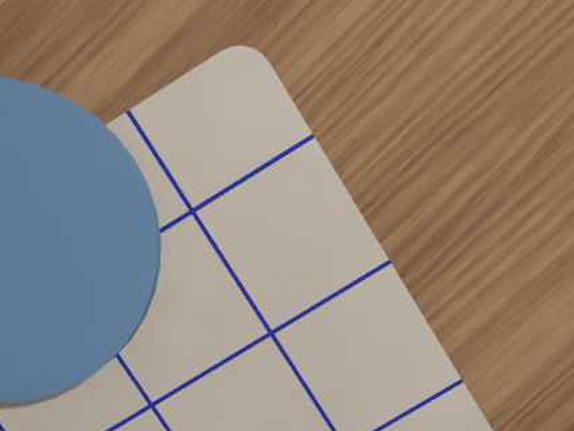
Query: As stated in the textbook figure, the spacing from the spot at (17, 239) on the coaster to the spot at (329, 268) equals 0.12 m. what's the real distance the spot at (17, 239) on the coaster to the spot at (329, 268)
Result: 0.12 m
